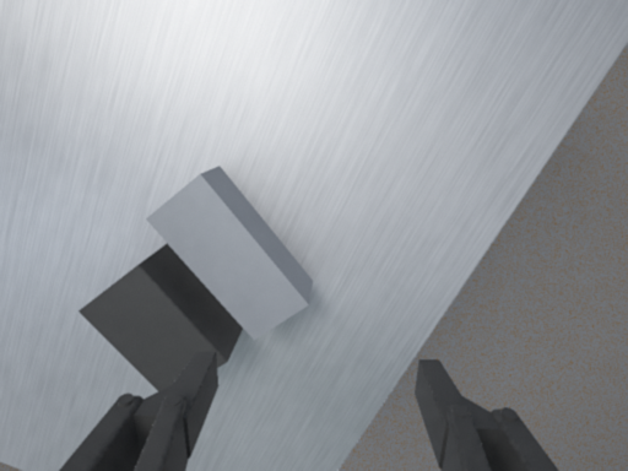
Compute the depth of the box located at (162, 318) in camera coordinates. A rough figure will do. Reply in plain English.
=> Roughly 26 centimetres.
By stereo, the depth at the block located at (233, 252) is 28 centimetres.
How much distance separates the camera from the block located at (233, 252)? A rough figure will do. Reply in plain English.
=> That's 28 centimetres.
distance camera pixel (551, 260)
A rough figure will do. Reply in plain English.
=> Depth: 132 centimetres.
